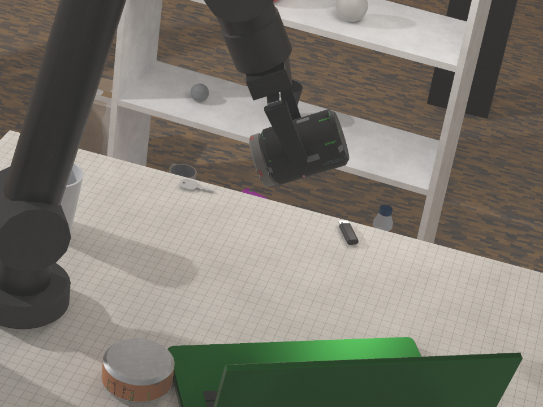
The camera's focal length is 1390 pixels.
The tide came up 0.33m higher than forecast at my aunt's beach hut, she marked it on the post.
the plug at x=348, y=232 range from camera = 1.98m.
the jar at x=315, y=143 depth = 1.73m.
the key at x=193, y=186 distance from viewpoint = 2.04m.
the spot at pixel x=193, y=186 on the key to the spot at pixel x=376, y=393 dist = 0.65m.
